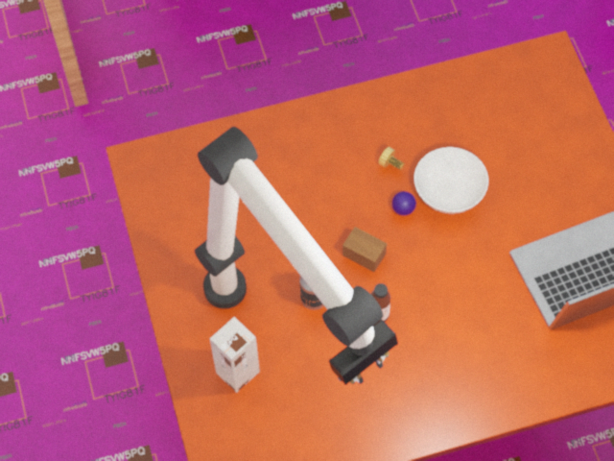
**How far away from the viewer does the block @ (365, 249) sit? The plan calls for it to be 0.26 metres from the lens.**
3.04 metres.

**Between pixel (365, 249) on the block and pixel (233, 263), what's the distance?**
0.31 metres.

